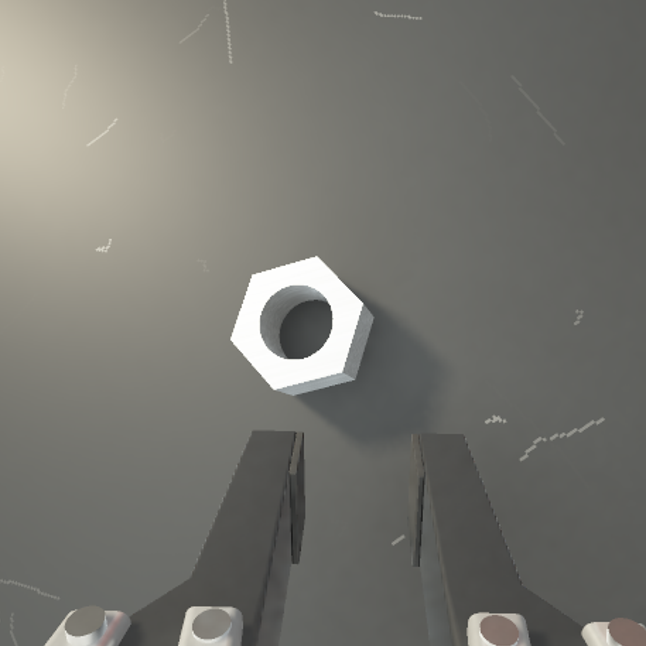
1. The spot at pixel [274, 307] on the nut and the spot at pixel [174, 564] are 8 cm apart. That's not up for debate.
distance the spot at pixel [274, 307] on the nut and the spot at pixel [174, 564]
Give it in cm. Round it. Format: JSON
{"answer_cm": 8}
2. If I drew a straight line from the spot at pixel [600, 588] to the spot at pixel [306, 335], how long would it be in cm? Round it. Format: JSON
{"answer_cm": 10}
